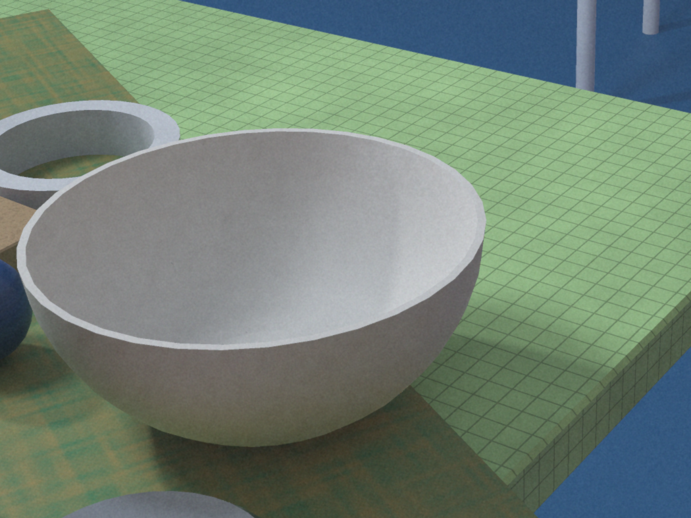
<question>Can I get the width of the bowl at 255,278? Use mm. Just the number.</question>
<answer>148</answer>
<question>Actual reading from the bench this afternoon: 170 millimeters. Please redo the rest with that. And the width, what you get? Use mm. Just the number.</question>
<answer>170</answer>
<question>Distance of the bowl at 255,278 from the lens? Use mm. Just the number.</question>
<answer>694</answer>
